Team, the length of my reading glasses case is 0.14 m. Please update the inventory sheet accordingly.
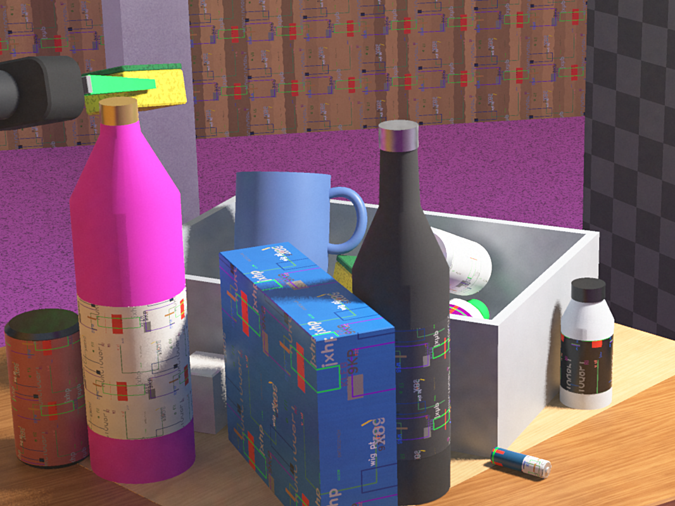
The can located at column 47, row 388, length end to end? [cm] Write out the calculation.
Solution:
Depth ≈ 142.4 cm
Opposite edges: (40, 309), (53, 469)
Size in pixels = sqrt((53 - 40)^2 + (469 - 309)^2) = 161 px
Focal length ≈ 1700 px
True size = depth * size in pixels / focal length = 142.4 * 161 / 1700 = 13.5 cm
